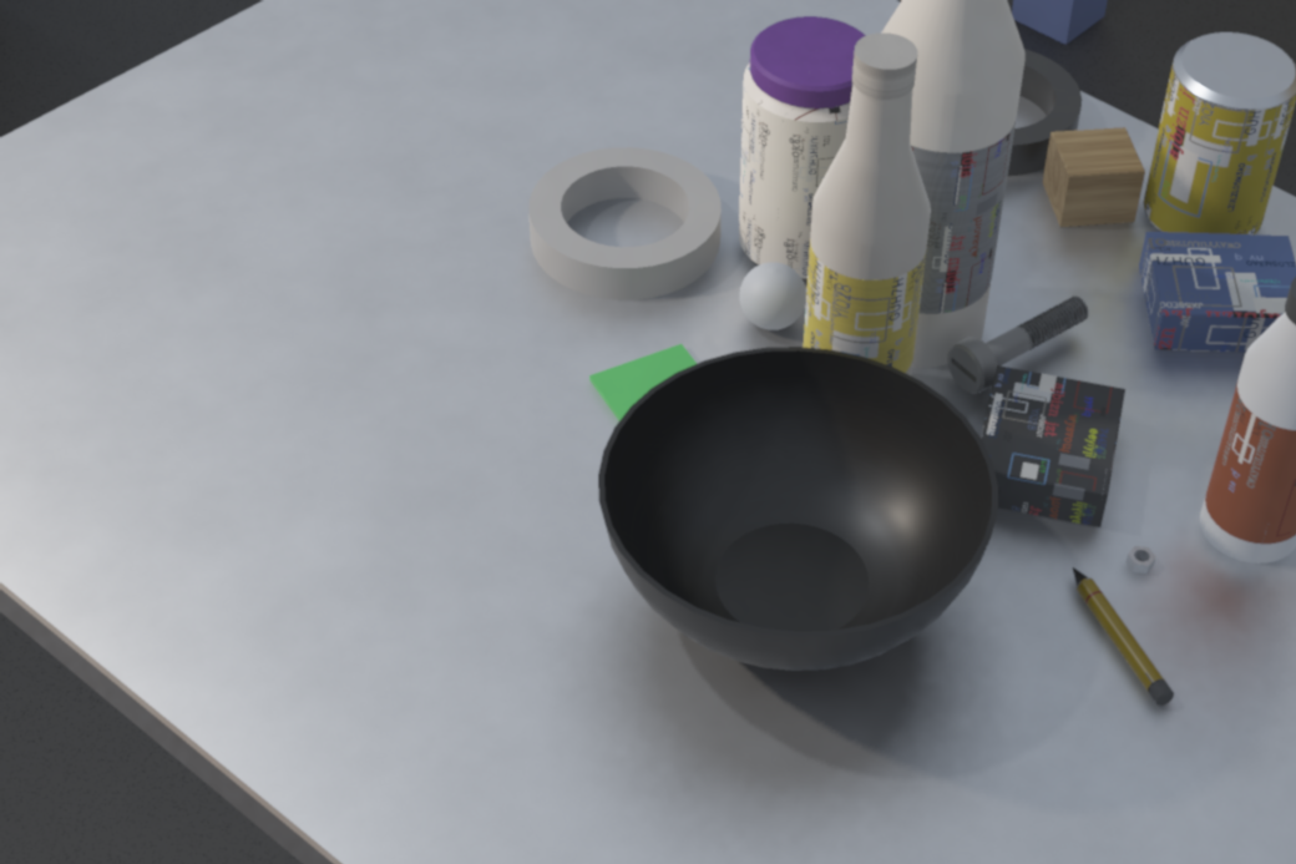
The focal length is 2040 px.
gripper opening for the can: 7.1cm.
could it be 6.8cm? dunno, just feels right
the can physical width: 7.1cm.
